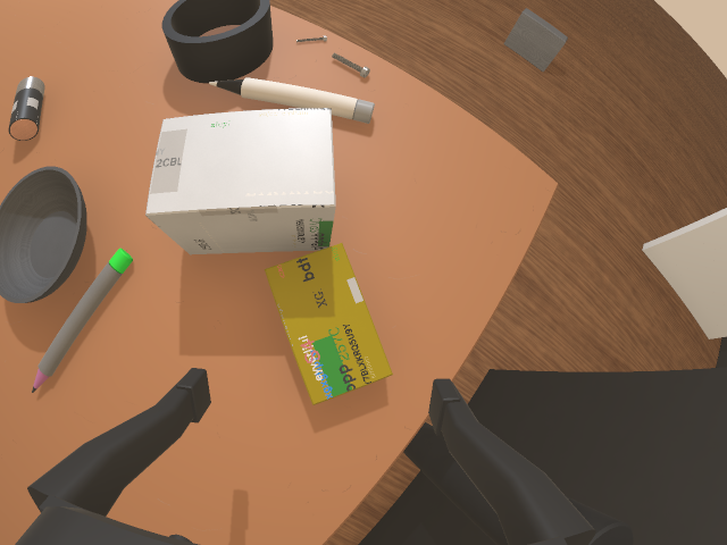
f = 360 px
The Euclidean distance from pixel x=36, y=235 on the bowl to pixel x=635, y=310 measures 1.55 meters.
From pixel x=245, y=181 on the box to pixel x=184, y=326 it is 0.11 meters.
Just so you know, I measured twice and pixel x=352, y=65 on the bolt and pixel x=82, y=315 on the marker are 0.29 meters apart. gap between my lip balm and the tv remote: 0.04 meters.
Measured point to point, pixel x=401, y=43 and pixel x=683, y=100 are 2.14 meters apart.
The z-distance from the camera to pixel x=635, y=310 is 1.07 meters.
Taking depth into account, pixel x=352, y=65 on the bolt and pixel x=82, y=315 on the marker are 0.29 meters apart.
